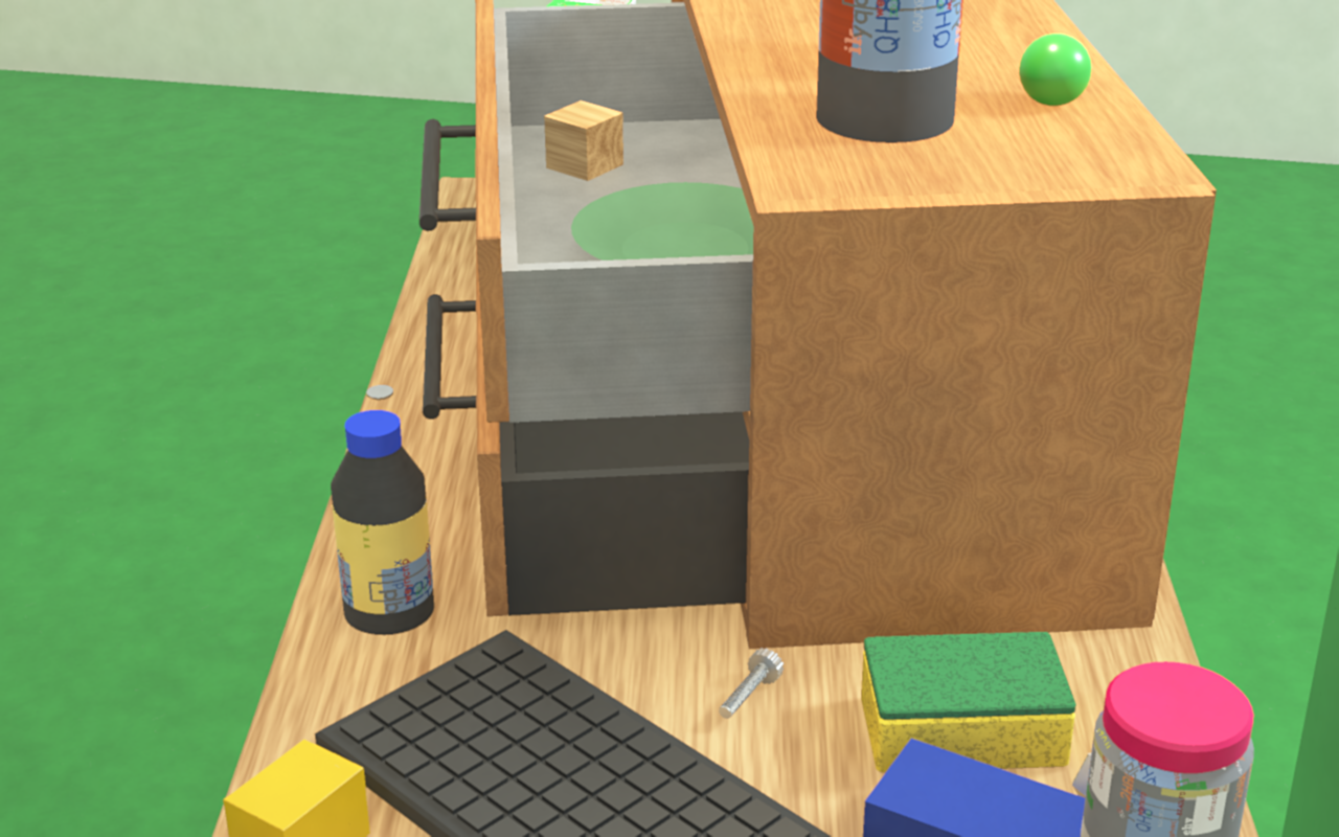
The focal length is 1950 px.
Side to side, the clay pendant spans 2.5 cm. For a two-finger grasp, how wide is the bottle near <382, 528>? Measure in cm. 5.1
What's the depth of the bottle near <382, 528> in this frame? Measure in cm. 106.7
